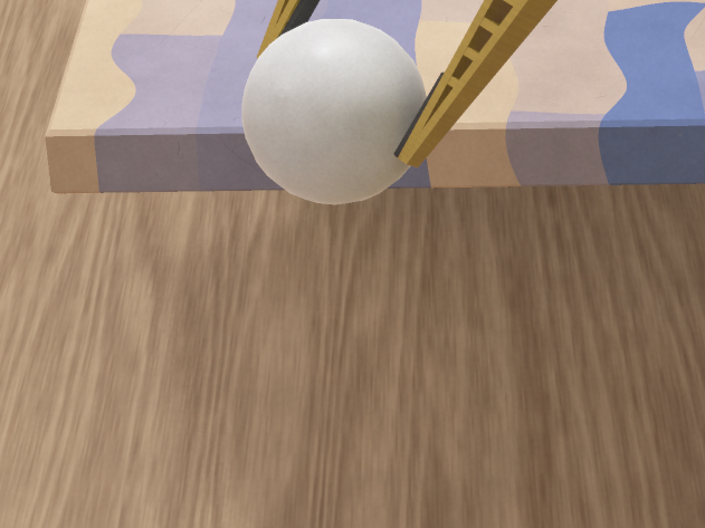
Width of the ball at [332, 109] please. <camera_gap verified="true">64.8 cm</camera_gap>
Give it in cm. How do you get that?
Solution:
Distance from the camera = 64.8 cm (your figure)
Edges: (245, 90), (408, 128)
Apparent size = sqrt((408 - 245)**2 + (128 - 90)**2) = 167 px
Focal length ~ 2180 px
True size = distance from the camera * apparent size / focal length = 64.8 * 167 / 2180 = 5.0 cm
